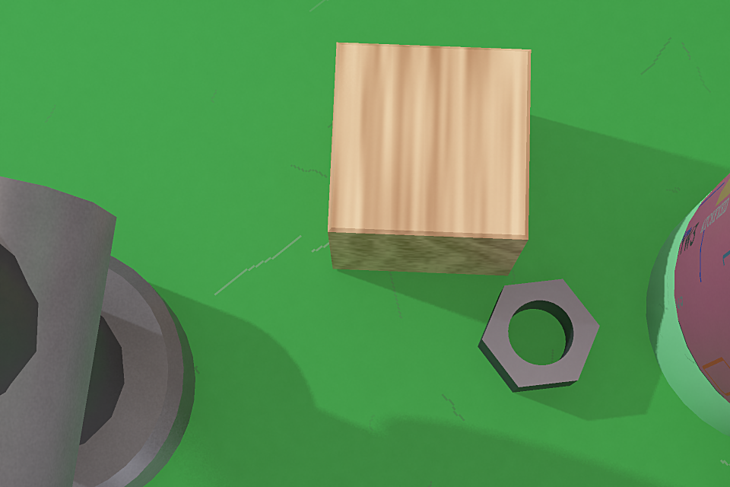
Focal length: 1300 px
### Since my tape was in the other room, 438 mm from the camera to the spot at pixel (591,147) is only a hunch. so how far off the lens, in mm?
434 mm

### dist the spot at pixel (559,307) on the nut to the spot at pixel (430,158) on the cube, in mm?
70 mm

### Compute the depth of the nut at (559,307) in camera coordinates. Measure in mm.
407 mm

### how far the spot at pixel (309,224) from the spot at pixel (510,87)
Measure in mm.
88 mm

